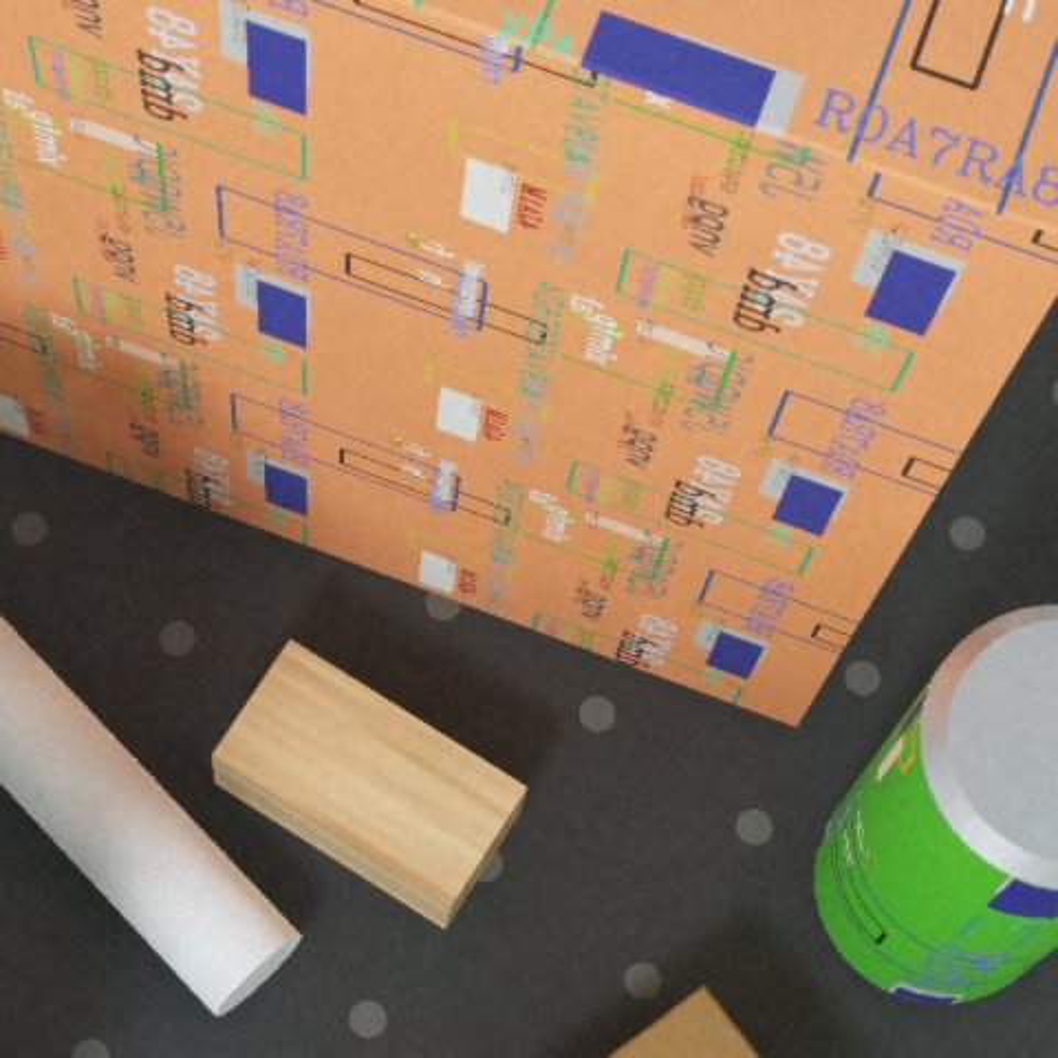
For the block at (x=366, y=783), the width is 3.5 cm.
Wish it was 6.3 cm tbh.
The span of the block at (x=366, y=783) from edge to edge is 3.5 cm.
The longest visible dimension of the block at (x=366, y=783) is 6.1 cm.
